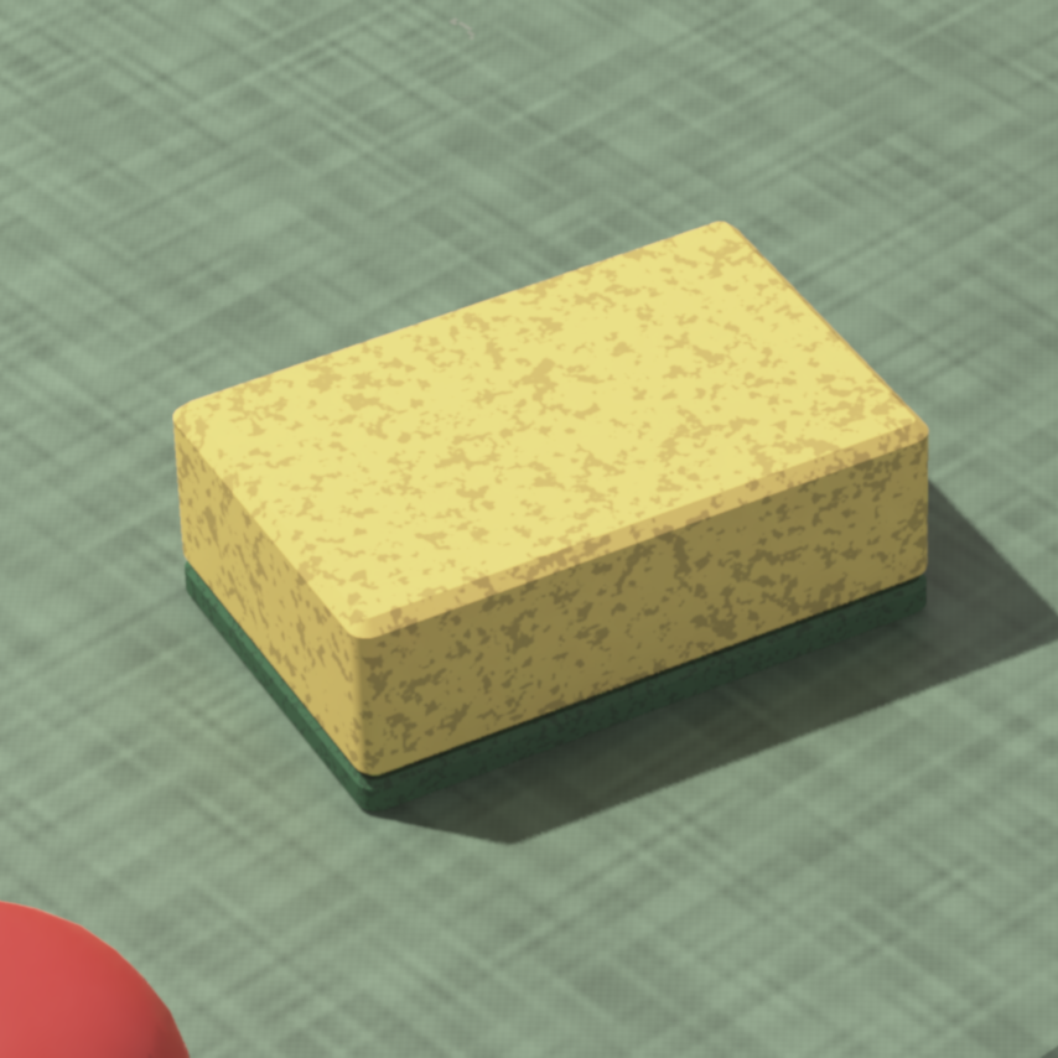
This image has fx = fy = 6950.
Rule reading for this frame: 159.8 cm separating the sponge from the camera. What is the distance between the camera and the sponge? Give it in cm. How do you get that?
Distance = 159.8 cm, as given
There's nothing to calculate: the depth is 159.8 cm.
